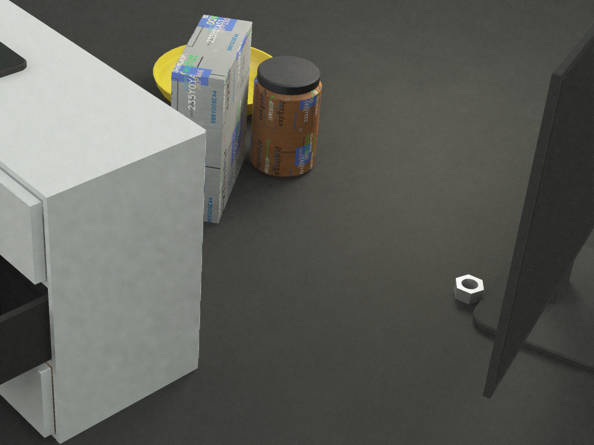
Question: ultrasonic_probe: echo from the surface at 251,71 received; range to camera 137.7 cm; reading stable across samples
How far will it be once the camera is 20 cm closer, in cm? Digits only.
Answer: 117.7

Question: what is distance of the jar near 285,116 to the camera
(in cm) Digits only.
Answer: 119.4

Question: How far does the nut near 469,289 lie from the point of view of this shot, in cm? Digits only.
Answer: 109.6

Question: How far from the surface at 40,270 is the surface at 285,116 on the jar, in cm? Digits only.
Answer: 41

